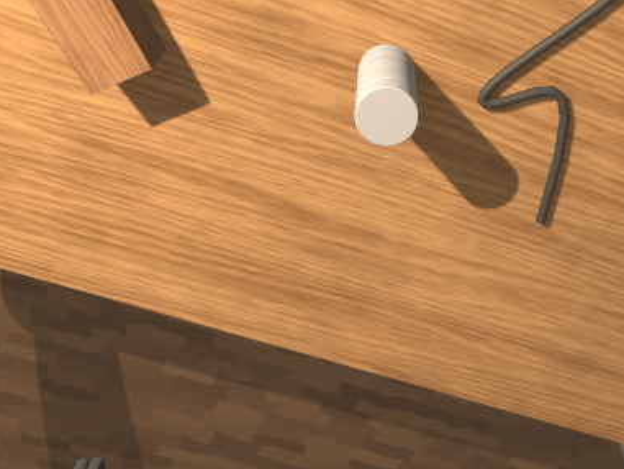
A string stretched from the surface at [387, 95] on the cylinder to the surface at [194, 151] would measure 12.7 cm.
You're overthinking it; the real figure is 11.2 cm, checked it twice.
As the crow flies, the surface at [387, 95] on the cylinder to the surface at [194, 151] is 11.2 cm.
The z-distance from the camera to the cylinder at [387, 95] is 28.8 cm.
